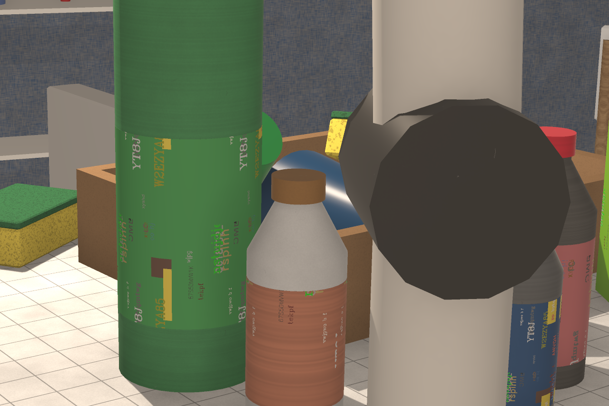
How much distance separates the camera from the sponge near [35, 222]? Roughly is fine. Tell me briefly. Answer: That's 41 inches.
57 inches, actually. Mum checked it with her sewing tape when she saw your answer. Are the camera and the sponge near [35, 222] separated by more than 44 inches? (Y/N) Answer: Y
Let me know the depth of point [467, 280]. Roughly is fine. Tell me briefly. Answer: The depth is 31 inches.
